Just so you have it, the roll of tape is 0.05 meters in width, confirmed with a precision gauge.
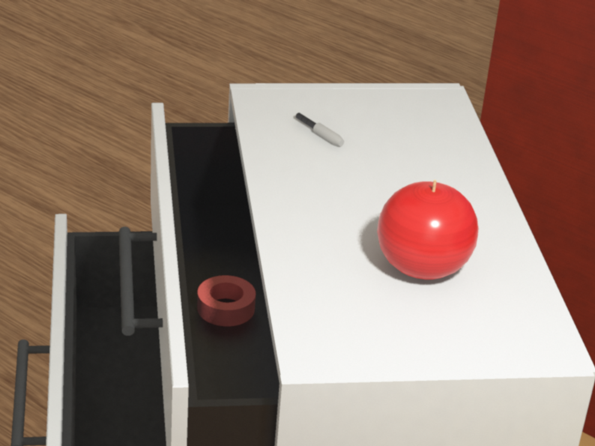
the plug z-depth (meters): 1.23
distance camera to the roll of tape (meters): 1.19
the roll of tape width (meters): 0.05
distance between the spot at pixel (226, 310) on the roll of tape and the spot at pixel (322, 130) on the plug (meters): 0.19
